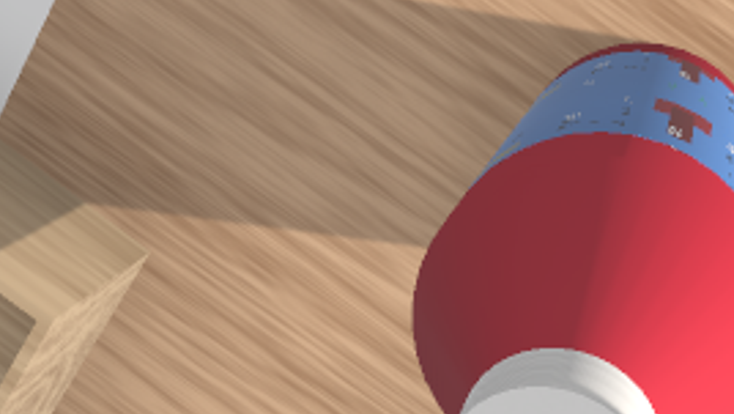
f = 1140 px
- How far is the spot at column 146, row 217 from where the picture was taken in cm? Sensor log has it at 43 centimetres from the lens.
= 43
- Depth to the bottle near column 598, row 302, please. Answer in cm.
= 20.3
